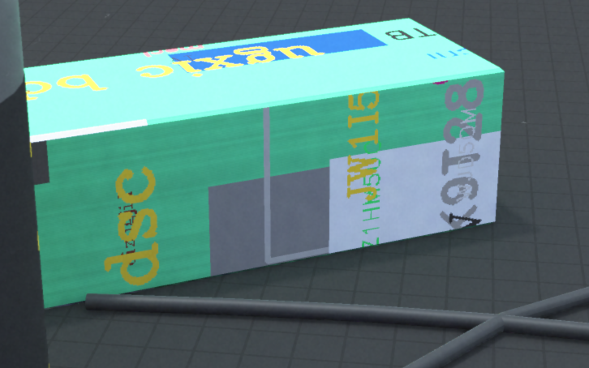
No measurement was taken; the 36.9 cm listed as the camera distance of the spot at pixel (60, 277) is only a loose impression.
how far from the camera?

27.7 cm

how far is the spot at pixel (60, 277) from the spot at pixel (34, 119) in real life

3.4 cm

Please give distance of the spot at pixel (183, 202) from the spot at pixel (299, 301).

3.3 cm

